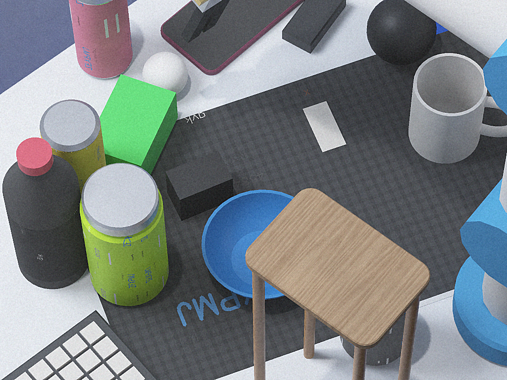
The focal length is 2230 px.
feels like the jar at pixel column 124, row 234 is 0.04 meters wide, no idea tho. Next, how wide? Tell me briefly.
0.07 meters or so.
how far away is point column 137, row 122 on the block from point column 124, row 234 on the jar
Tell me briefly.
Close to 0.19 meters.
